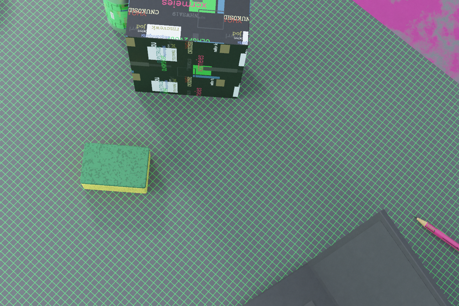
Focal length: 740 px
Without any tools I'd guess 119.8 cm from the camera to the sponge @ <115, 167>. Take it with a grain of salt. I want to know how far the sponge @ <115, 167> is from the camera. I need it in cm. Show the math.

Real size ≈ 9.5 cm
Endpoints: (82, 165), (148, 170)
Size in pixels = √((148 − 82)² + (170 − 165)²) = 66 px
Depth = focal length × real size ÷ size in pixels = 740 × 9.5 ÷ 66 = 106.5 cm
